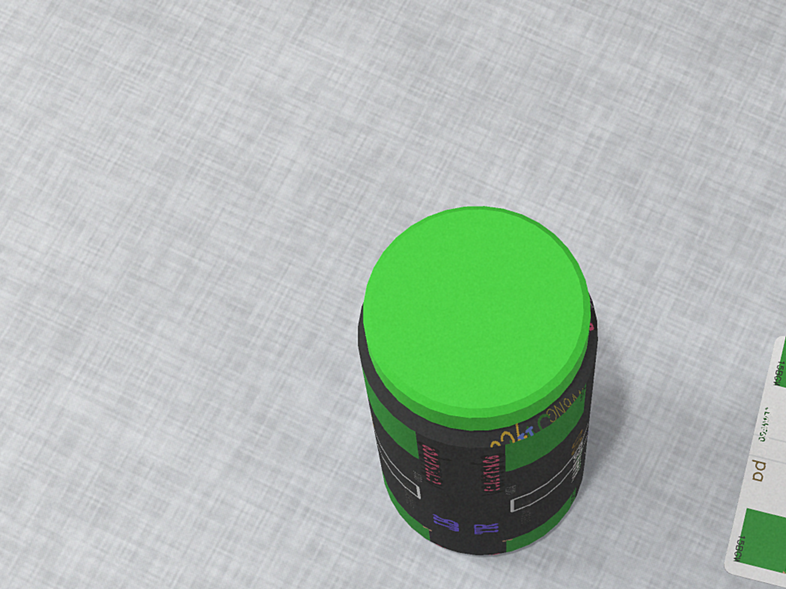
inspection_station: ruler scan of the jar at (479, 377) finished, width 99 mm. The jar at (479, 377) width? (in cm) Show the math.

Actual span = 9.9 cm (your figure)
Answer: 9.9 cm
